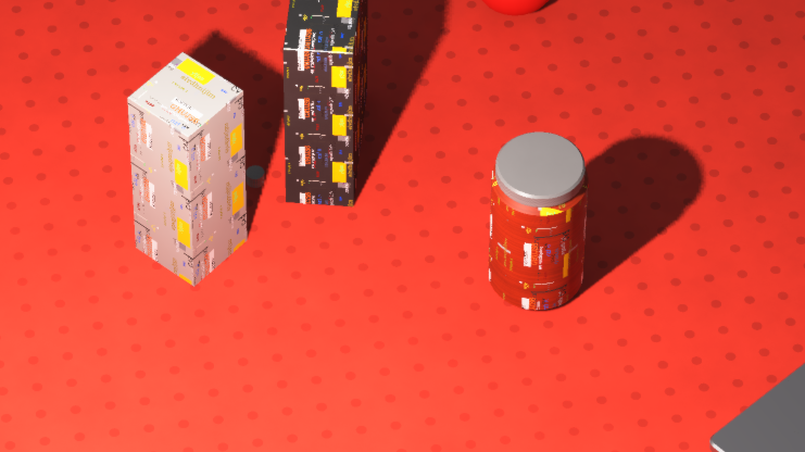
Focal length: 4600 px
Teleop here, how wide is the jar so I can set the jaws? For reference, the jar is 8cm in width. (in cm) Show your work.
True span = 8.0 cm, as given
Answer: 8.0 cm
